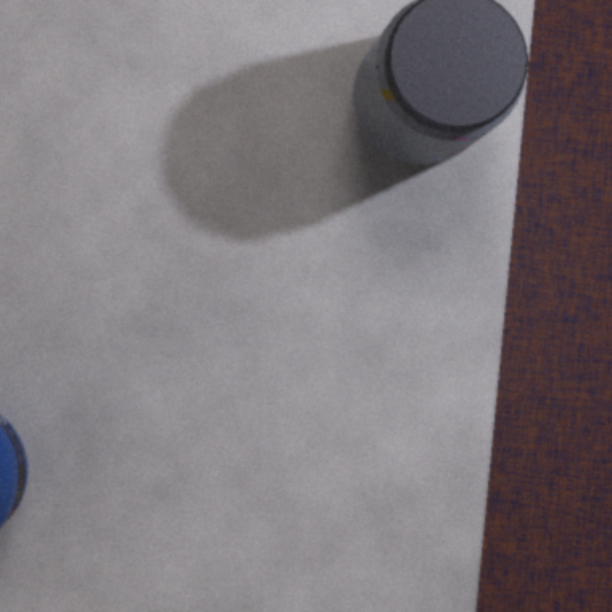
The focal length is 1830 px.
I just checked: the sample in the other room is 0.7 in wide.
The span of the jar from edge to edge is 3.2 in.
